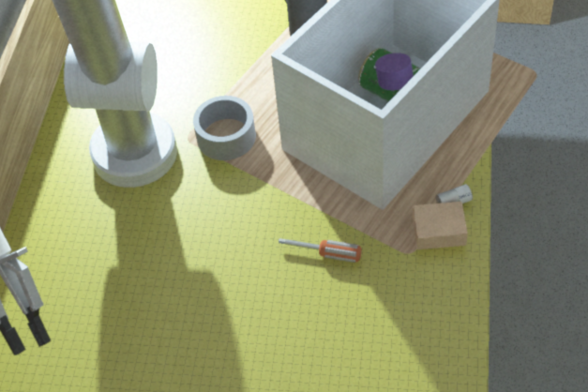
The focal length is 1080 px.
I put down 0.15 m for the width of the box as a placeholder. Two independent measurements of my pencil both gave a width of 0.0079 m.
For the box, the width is 0.08 m.
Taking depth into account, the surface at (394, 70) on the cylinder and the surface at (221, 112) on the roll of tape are 0.3 m apart.
